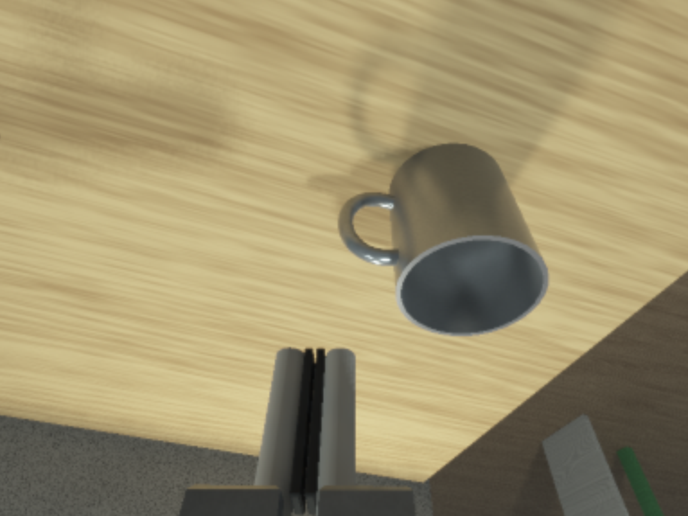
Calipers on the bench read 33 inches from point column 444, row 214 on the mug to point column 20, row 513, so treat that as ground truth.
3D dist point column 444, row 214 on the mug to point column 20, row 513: 33 inches
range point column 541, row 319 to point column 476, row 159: 11 inches
